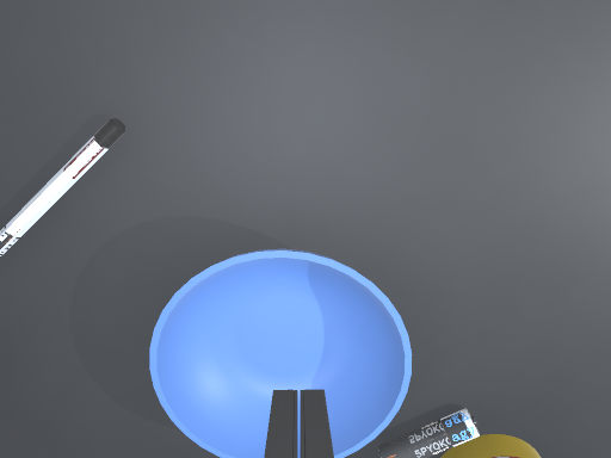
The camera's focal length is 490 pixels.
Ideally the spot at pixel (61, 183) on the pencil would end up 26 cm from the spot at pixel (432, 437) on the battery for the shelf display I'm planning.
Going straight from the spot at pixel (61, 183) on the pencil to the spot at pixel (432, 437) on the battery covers 21.1 cm.
